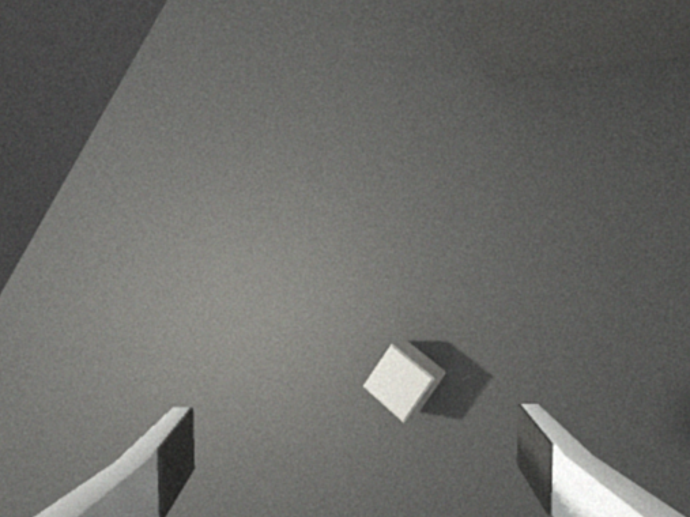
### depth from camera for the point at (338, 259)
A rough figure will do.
I'd estimate 26 cm.

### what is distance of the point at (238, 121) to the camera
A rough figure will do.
30 cm.

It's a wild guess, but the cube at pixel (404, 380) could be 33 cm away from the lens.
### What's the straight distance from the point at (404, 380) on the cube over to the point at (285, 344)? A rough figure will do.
Around 9 cm.

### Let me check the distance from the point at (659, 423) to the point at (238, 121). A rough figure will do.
29 cm or so.

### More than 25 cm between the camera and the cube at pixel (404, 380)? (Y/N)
N.

